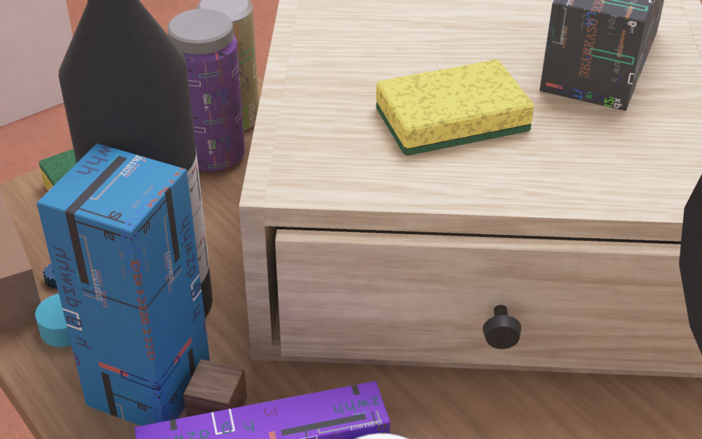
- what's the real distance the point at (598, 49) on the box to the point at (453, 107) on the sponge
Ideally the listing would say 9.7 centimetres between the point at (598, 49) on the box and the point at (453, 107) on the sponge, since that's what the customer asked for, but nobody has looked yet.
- approx. 12.2 centimetres
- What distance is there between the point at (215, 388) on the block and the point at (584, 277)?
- approx. 27.9 centimetres
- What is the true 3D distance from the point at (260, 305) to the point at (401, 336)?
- approx. 10.9 centimetres
